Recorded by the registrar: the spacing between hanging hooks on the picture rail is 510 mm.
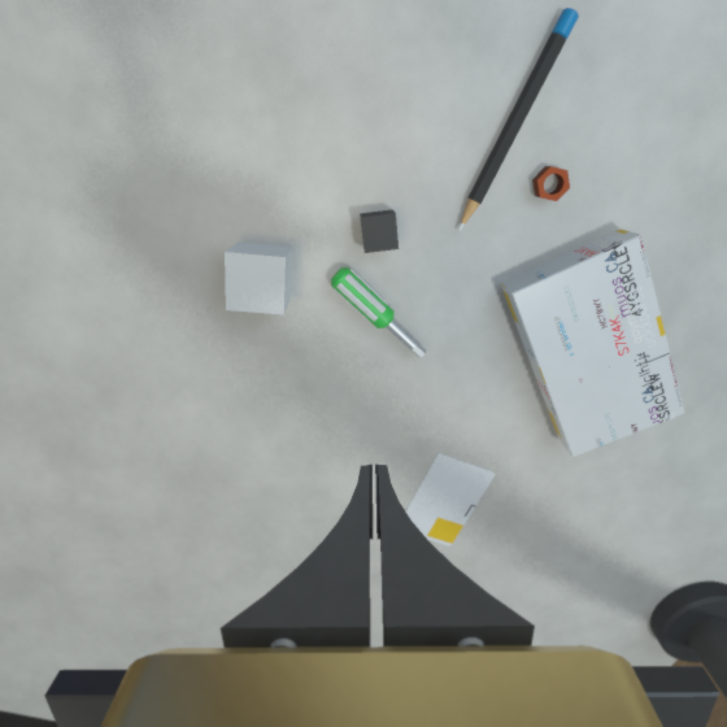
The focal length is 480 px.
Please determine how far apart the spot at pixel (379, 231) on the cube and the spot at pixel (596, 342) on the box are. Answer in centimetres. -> 16.7 cm.
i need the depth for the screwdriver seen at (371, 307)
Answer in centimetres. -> 32.8 cm.
